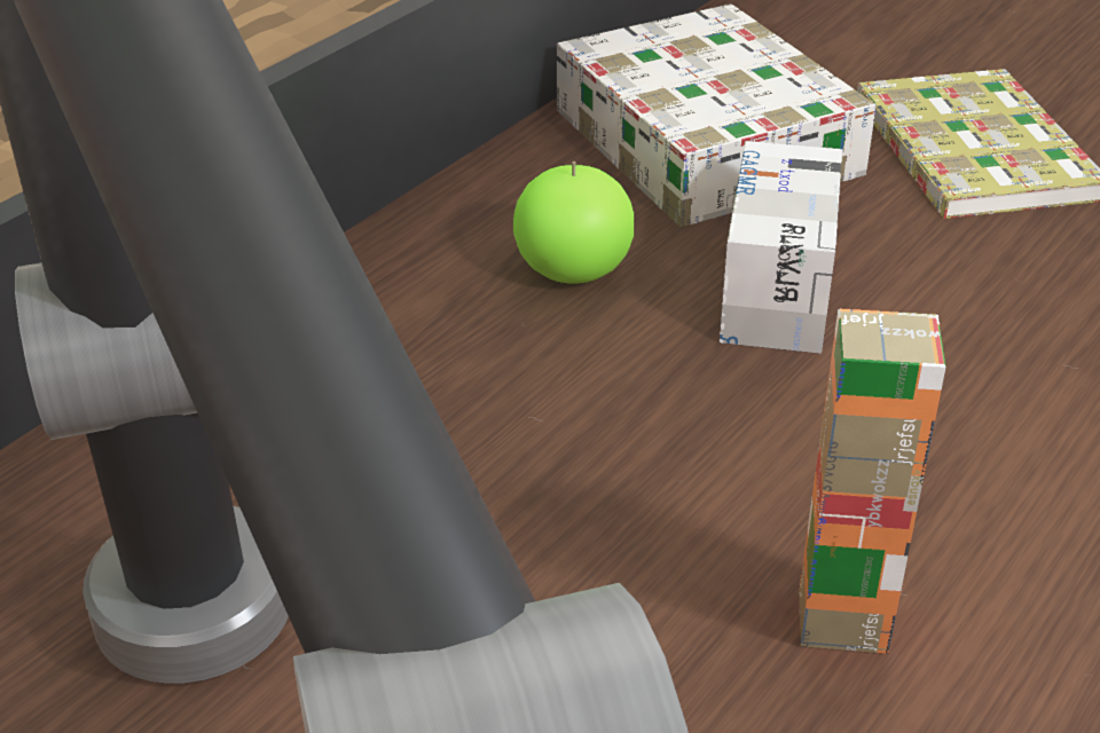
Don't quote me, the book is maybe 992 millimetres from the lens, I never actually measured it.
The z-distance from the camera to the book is 1136 millimetres.
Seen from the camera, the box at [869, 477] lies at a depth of 679 millimetres.
